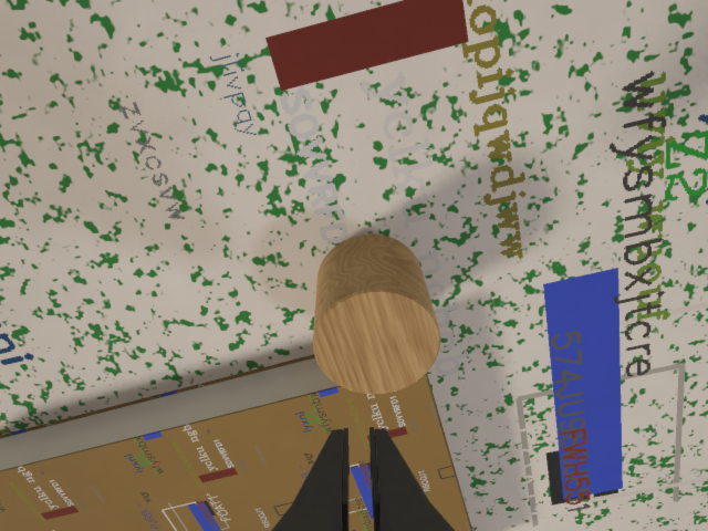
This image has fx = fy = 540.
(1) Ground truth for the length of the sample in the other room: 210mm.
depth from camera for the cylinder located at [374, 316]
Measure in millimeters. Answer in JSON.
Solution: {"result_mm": 199}
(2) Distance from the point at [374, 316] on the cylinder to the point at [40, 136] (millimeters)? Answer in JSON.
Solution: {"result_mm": 151}
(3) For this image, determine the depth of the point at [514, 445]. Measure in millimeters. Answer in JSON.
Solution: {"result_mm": 299}
